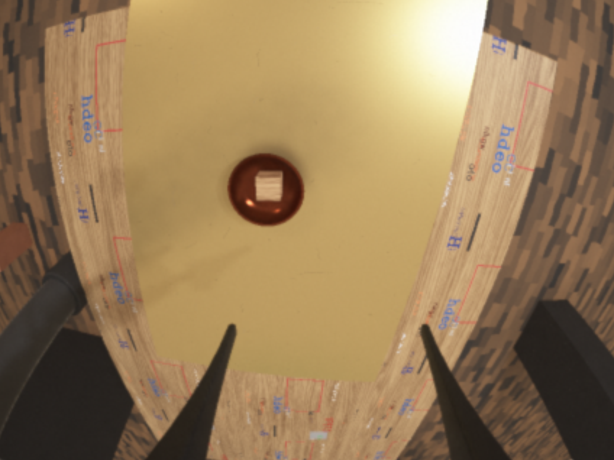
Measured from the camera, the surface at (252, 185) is 35 centimeters away.
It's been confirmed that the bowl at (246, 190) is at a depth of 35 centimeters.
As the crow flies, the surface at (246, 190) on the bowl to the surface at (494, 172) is 29 centimeters.
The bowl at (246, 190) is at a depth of 35 centimeters.
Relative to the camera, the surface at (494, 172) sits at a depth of 33 centimeters.
